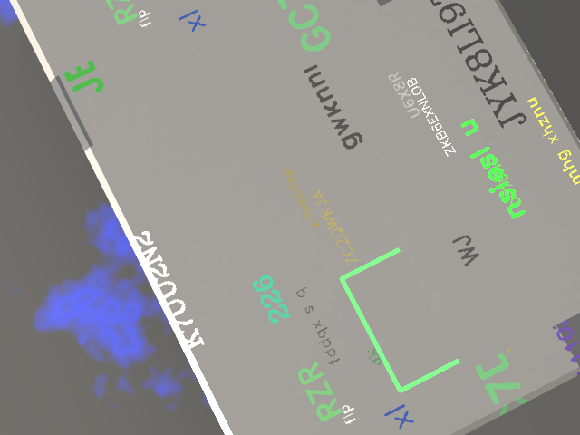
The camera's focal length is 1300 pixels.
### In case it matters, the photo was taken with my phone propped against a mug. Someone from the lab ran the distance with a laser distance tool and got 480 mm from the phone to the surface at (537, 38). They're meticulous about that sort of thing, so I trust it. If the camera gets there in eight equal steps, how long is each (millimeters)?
It works out to 60 mm.

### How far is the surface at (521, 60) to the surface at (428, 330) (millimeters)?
Straight line: 34 mm.

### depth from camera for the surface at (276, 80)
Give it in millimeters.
Depth: 153 mm.

